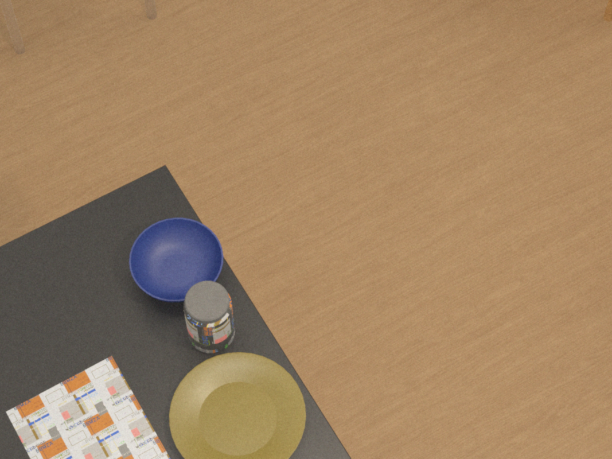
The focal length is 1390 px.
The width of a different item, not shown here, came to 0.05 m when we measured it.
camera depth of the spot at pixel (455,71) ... 3.81 m
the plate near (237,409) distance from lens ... 2.45 m
